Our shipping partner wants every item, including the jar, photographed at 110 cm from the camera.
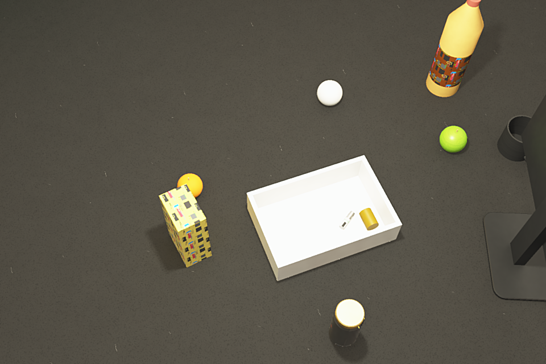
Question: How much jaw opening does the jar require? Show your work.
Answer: Distance ≈ 126.9 cm
Opposite edges: (332, 318), (360, 328)
Apparent size = √((360 − 332)² + (328 − 318)²) = 30 px
Focal length ≈ 630 px
Actual size = distance × apparent size / focal length = 126.9 × 30 / 630 = 6.0 cm
